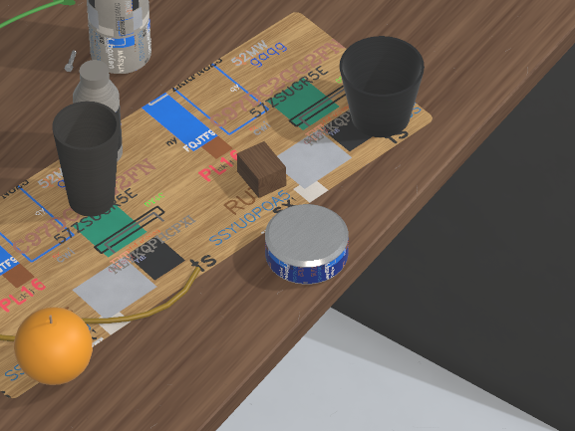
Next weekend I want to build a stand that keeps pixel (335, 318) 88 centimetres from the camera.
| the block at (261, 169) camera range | 335 centimetres |
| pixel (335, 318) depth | 430 centimetres |
